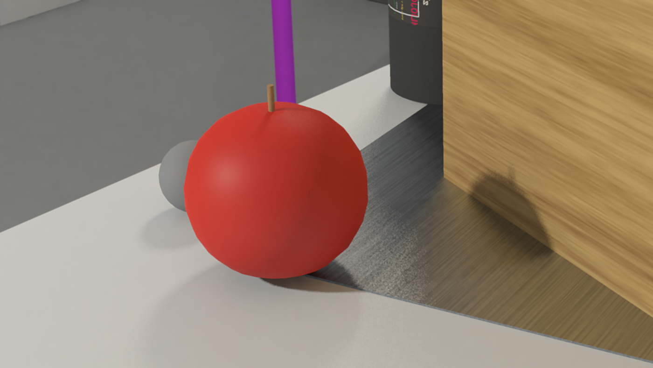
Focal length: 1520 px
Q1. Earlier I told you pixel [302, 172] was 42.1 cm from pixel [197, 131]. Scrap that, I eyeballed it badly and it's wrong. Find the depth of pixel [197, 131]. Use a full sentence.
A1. Along the camera's viewing axis, pixel [197, 131] is 273.2 cm out.

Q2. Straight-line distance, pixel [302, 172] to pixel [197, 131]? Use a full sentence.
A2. In the real scene, pixel [302, 172] and pixel [197, 131] are separated by 219.3 cm, point to point.

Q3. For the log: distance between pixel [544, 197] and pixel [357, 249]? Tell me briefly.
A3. Straight-line distance, pixel [544, 197] to pixel [357, 249]: 7.7 cm.

